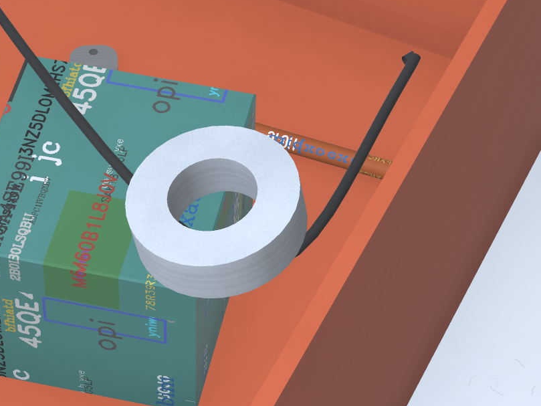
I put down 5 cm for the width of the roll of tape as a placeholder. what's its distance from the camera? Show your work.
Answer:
True span ≈ 6.0 cm
Edges: (134, 239), (300, 184)
Span in pixels = sqrt((300 - 134)^2 + (239 - 184)^2) = 175 px
Focal length ≈ 2150 px
Distance from the camera = focal length * true span / span in pixels = 2150 * 6.0 / 175 = 73.7 cm
